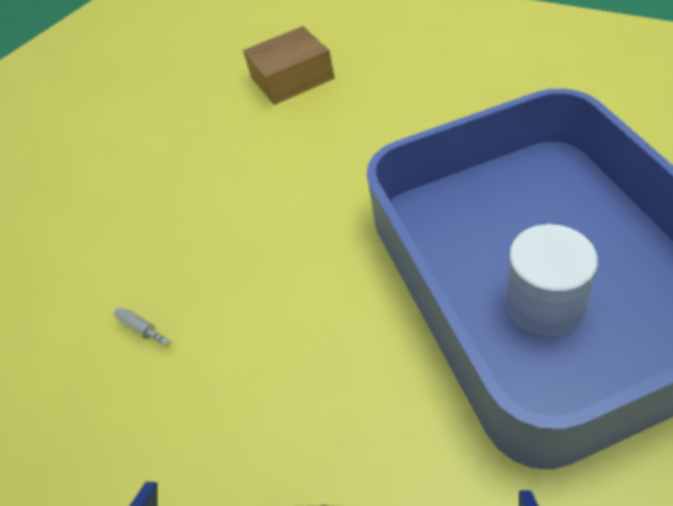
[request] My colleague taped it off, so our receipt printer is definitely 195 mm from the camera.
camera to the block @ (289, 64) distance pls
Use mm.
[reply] Approx. 399 mm.
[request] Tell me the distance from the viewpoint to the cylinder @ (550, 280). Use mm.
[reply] Approx. 242 mm.
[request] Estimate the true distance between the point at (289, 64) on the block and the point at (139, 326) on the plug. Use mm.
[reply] Approx. 197 mm.
